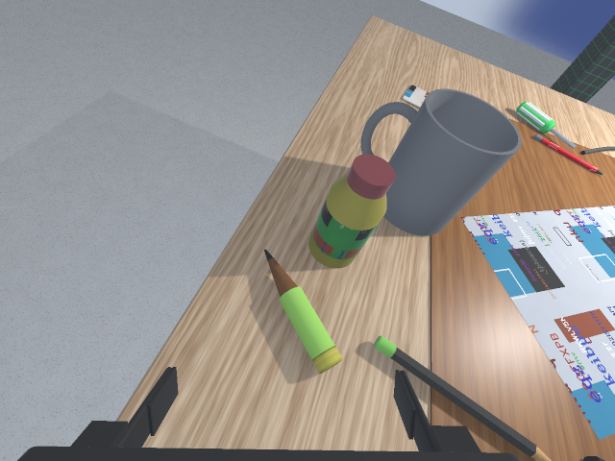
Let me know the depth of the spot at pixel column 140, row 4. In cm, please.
226.8 centimeters.

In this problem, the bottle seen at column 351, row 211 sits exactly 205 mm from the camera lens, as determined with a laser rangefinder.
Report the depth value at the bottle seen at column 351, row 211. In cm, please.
20.5 centimeters.

